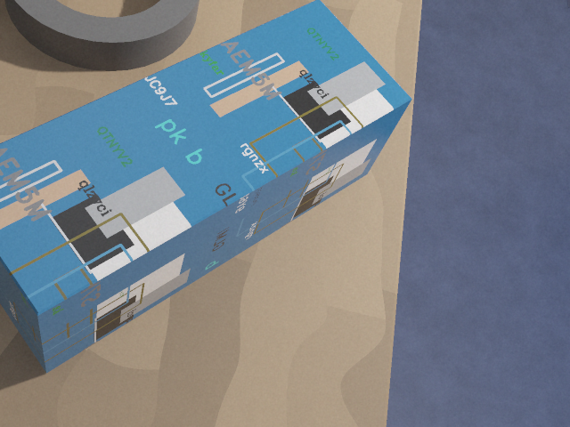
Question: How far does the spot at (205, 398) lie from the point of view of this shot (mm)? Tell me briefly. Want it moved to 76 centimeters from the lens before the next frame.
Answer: Maybe 351 millimetres.

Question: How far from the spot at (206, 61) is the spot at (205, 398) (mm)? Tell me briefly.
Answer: About 156 millimetres.

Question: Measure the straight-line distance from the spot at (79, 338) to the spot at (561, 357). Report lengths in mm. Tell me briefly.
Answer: Just about 1339 millimetres.

